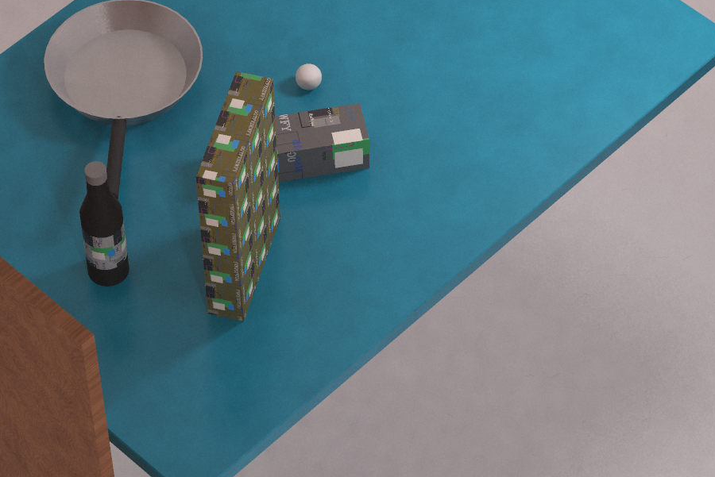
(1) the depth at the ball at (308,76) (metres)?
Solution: 4.27 meters
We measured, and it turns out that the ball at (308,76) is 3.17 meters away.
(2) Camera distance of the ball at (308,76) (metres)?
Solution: 3.17 meters
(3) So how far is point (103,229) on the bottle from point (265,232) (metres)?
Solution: 0.18 meters
